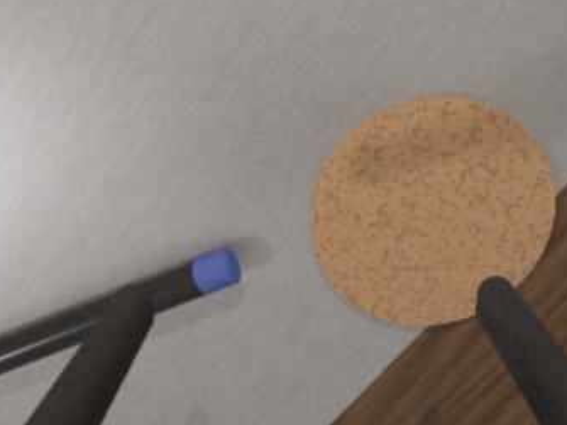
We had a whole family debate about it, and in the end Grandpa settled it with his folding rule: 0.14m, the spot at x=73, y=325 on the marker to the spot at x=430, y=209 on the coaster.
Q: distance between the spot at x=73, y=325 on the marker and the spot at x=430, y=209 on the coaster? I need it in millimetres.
Going straight from the spot at x=73, y=325 on the marker to the spot at x=430, y=209 on the coaster covers 140 millimetres.
